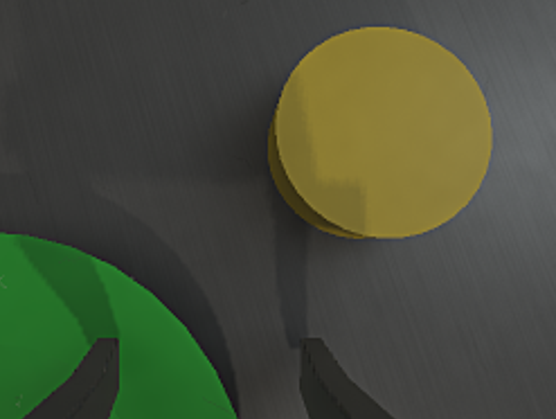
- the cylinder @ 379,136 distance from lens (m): 0.159
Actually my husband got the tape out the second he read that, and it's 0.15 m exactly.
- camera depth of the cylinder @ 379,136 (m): 0.15
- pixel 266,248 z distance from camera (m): 0.179
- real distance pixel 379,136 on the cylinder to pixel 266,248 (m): 0.052
